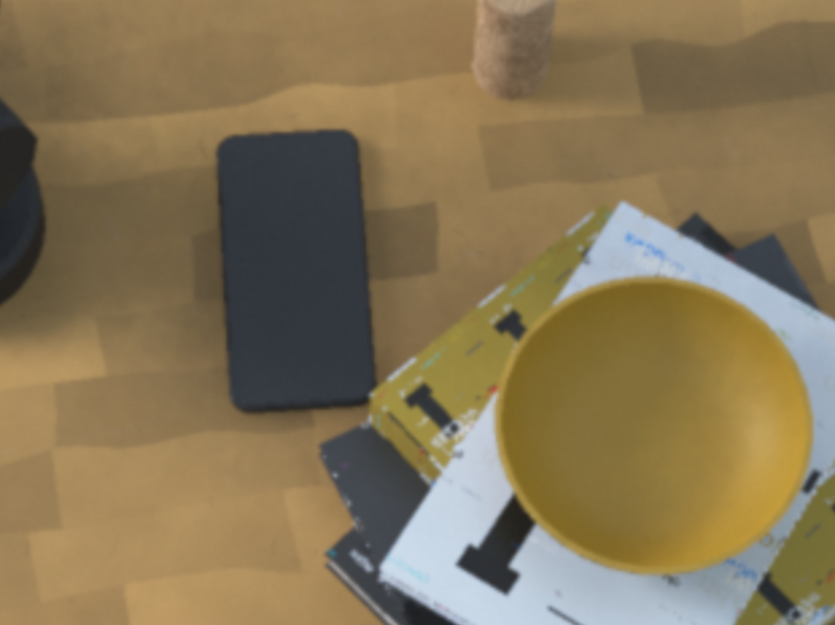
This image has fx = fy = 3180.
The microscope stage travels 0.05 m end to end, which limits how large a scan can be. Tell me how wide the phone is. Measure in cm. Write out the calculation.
Distance from the camera ≈ 150.8 cm
Opposite edges: (224, 275), (367, 266)
Size in the image = √((367 − 224)² + (275 − 266)²) = 143 px
Physical size = distance from the camera × size in the image ÷ focal length = 150.8 × 143 ÷ 3180 = 6.8 cm
